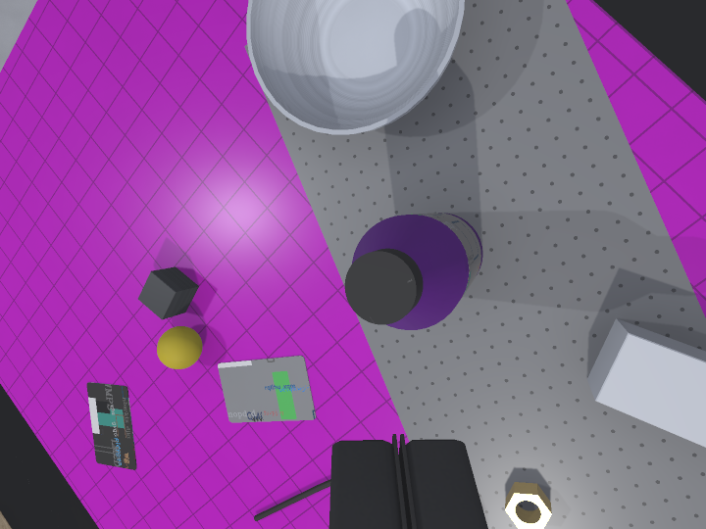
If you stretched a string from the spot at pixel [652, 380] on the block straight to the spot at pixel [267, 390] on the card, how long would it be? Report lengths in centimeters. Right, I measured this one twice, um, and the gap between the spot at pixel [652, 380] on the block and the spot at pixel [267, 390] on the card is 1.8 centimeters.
1.8 centimeters can't be right. It looks like about 27.4 centimeters.
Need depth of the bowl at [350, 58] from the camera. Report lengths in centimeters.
31.9 centimeters
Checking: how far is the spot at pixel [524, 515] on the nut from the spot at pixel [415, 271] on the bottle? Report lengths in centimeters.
23.4 centimeters
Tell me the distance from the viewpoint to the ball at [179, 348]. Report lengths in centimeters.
36.8 centimeters
